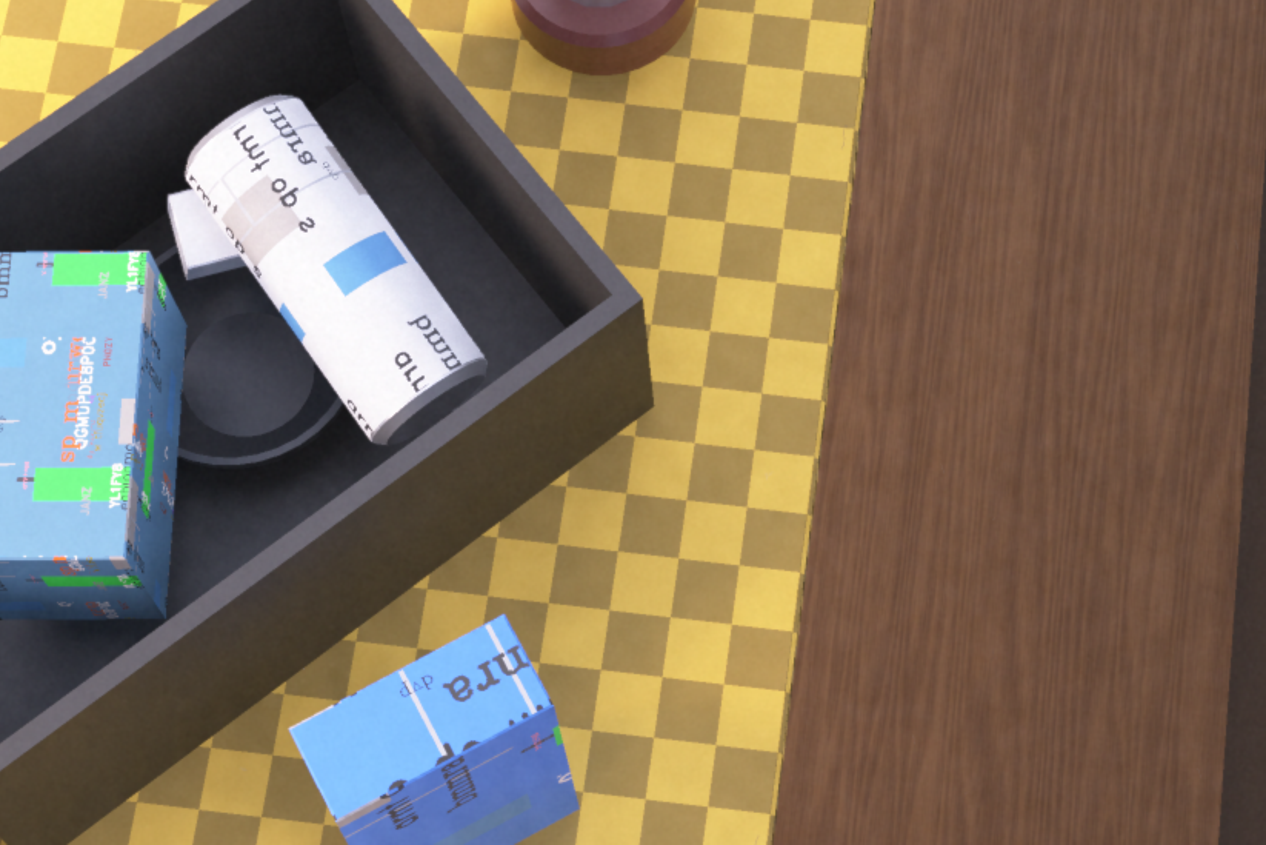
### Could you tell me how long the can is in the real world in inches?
About 5.4 inches.

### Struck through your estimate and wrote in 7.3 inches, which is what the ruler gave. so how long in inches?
7.3 inches.

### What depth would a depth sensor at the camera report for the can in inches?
About 65.2 inches.

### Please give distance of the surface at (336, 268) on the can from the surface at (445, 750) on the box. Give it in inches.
About 10.9 inches.

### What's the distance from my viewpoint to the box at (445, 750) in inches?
About 59 inches.

